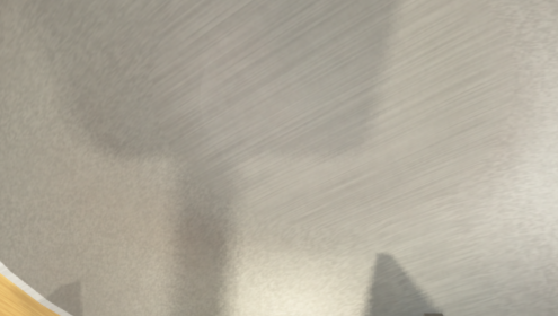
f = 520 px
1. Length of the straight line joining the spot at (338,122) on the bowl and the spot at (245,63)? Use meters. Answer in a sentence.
I'd say 0.029 meters.
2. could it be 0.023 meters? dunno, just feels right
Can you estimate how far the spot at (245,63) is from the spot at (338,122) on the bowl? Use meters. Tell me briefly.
Around 0.029 meters, point to point.
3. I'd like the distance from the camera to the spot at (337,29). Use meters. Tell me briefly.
About 0.116 meters.
